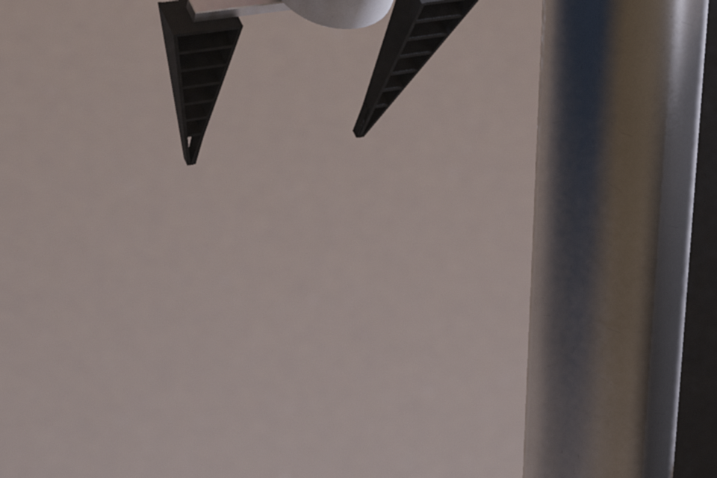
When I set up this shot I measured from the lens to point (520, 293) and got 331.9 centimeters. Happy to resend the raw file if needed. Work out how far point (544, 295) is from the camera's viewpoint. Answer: ~54.3 centimeters
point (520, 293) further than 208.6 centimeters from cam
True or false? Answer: True
